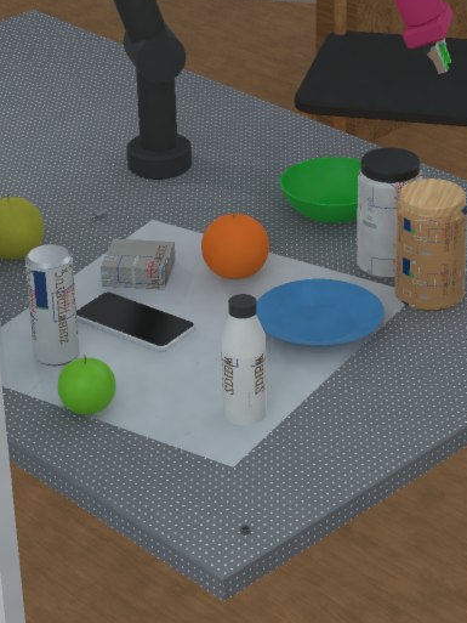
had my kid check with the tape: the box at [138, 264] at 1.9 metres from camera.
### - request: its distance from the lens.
1.9 metres.

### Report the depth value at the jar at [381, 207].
1.86 metres.

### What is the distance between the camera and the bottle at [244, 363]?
1.65 metres.

